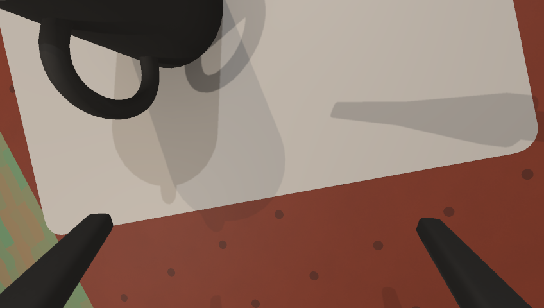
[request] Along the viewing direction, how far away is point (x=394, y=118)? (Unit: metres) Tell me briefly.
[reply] Depth: 0.181 meters.
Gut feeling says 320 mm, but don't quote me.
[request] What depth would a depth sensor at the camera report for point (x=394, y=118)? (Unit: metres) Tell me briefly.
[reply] 0.181 meters from the camera.
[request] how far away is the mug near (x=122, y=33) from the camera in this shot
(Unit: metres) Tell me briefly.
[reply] About 0.142 meters from the camera.
